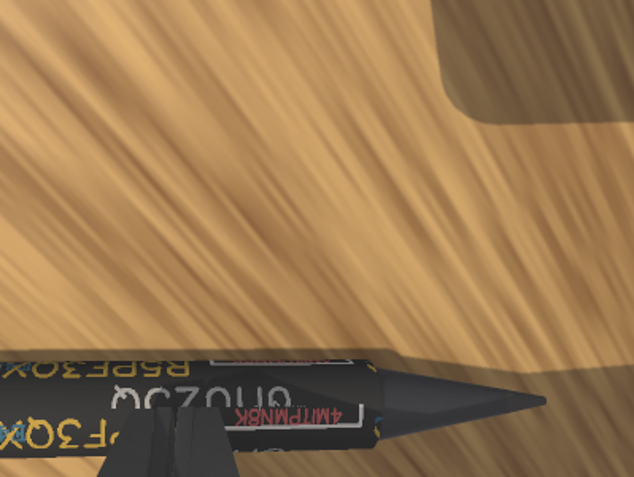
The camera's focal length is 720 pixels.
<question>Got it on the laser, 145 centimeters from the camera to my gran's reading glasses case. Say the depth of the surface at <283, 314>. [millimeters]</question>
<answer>112</answer>
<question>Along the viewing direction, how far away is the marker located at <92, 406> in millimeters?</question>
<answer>99</answer>
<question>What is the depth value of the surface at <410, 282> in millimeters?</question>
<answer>114</answer>
